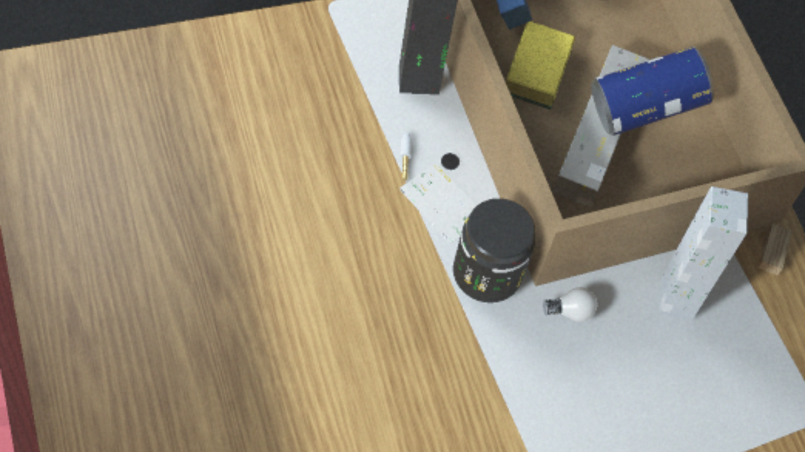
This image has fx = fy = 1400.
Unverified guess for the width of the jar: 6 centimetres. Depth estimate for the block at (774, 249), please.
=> 155 centimetres
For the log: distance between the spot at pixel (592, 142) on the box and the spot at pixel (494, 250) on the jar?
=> 22 centimetres
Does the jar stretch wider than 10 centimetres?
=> no
